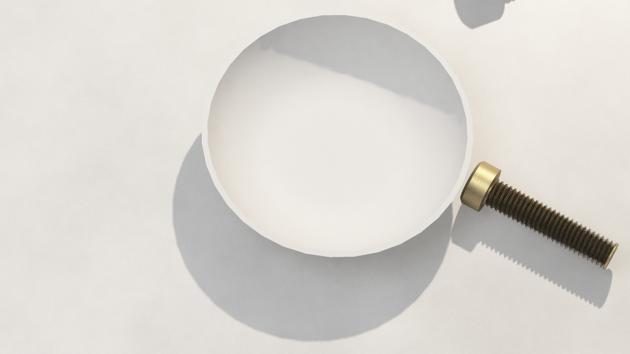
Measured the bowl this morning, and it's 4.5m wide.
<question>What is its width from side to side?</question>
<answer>Roughly 0.139m. The 4.5m figure must have the wrong number or unit.</answer>
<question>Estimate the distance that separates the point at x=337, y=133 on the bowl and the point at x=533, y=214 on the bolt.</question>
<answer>Around 0.113m.</answer>
